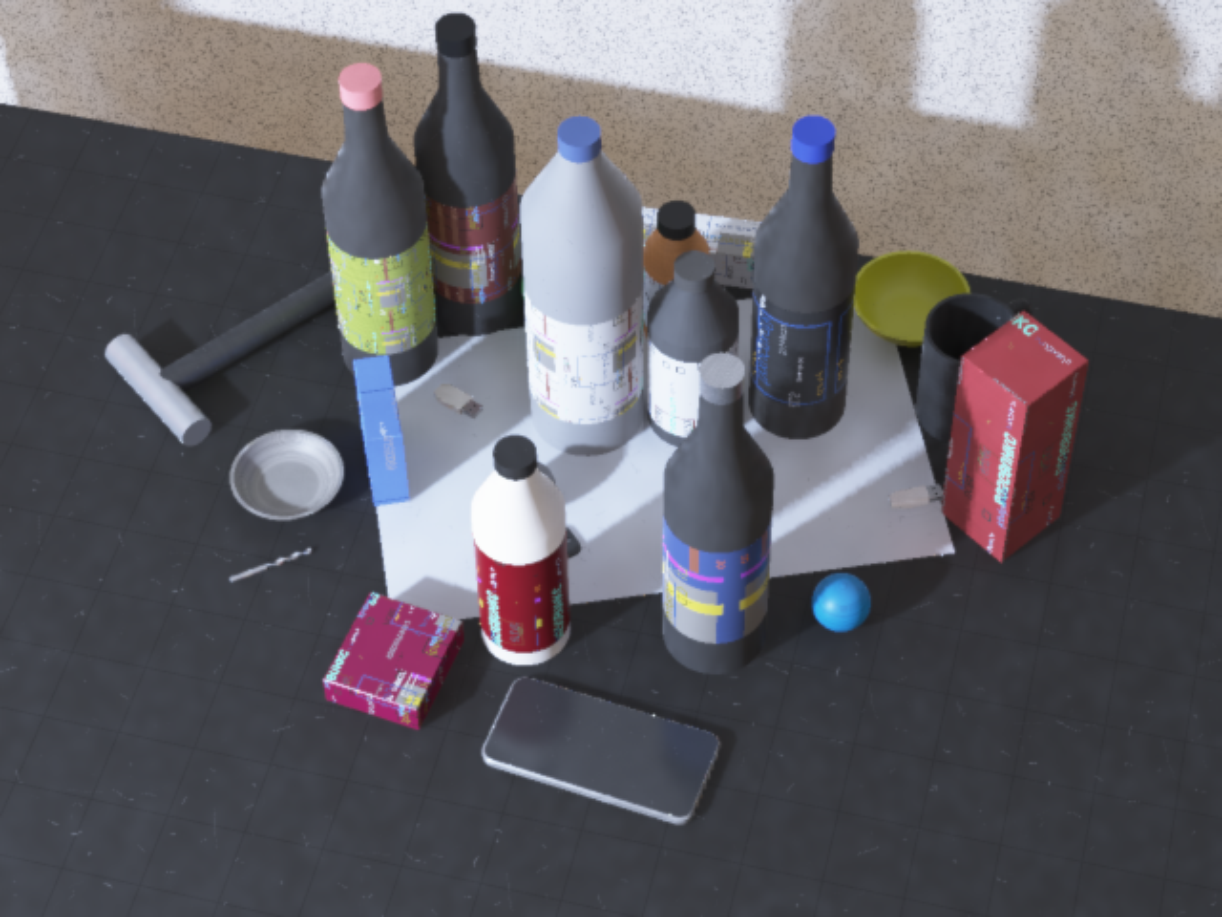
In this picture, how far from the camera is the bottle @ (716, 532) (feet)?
I'd estimate 6.4 feet.
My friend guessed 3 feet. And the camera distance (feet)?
It's about 6.4 feet away.
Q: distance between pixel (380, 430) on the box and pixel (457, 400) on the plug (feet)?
~0.4 feet
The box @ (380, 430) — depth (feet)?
Roughly 7 feet from the viewpoint.
